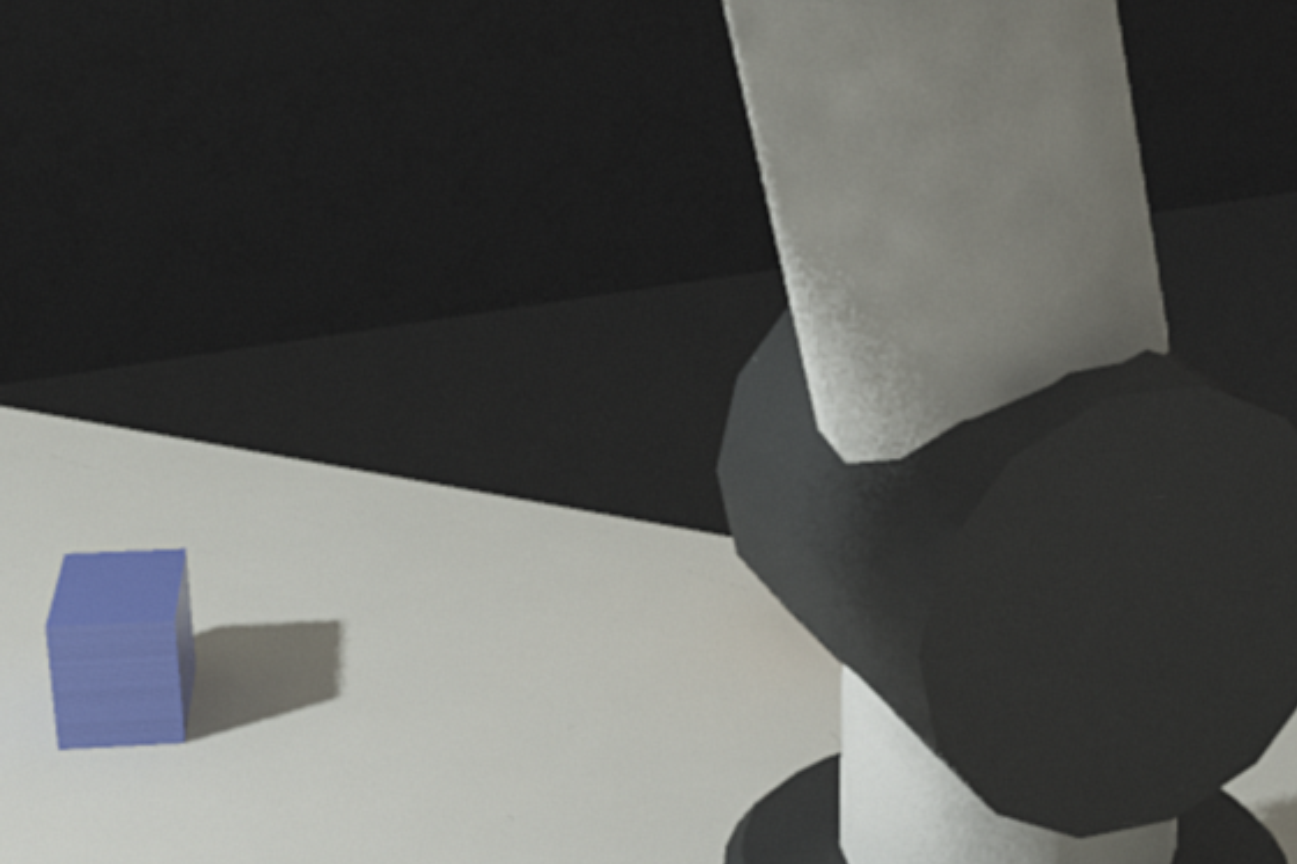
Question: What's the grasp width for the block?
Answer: For the block, the width is 37 mm.

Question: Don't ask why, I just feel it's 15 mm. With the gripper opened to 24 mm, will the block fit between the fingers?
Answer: Nope.

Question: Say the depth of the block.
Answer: The range from the camera to the block is 707 mm.

